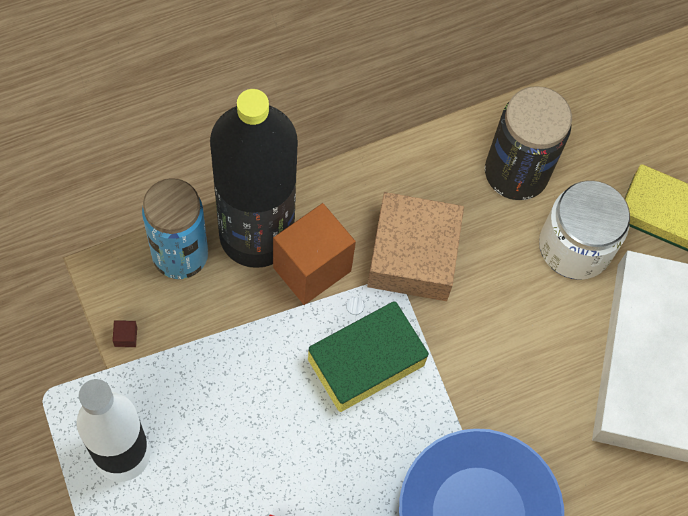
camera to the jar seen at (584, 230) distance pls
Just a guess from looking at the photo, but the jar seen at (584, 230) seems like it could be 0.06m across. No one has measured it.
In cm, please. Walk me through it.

Actual span ≈ 8.6 cm
Endpoints: (549, 212), (619, 247)
Span in pixels = sqrt((619 - 549)^2 + (247 - 212)^2) = 78 px
Focal length ≈ 1280 px
Distance = focal length * actual span / span in pixels = 1280 * 8.6 / 78 = 141.1 cm
